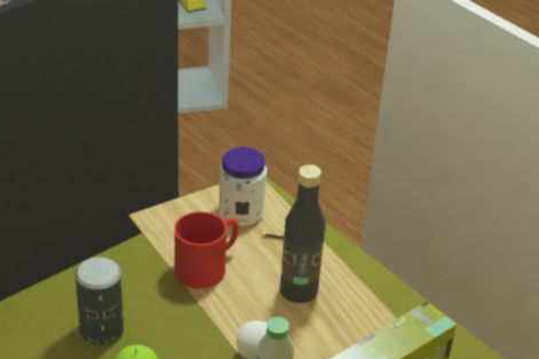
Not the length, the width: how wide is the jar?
Measured across, the jar comes to 0.07 m.
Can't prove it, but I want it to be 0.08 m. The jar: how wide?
The span of the jar from edge to edge is 0.07 m.
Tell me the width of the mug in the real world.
In reality, the mug is 0.08 m wide.
